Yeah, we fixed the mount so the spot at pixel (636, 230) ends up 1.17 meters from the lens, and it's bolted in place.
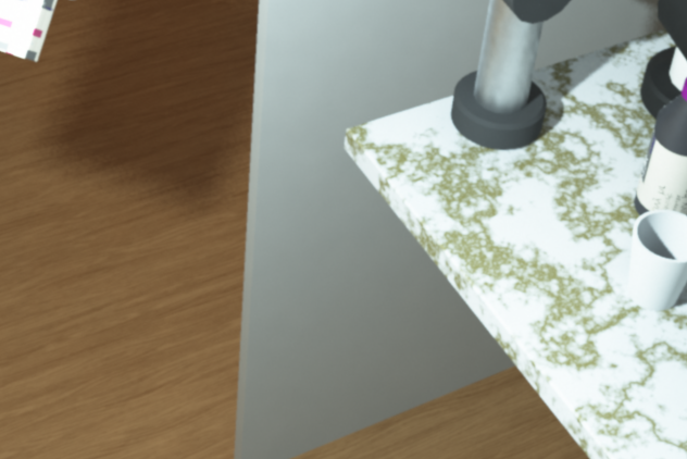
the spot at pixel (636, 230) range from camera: 1.17 meters
